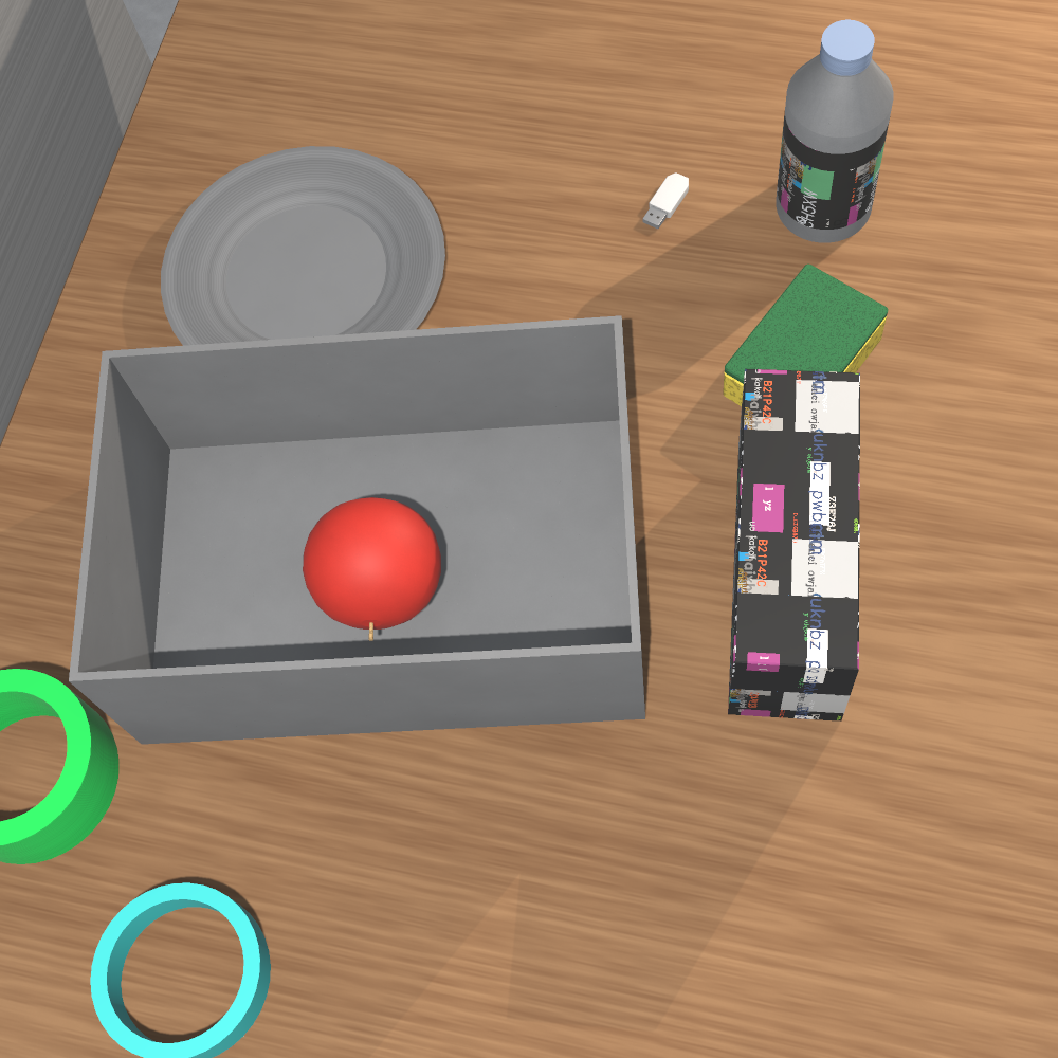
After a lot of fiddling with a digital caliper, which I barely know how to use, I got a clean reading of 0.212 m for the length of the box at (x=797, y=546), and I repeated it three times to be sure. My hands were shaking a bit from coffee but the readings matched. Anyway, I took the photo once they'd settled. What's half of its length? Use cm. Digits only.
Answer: 10.6
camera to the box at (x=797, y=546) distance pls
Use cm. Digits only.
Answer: 88.7
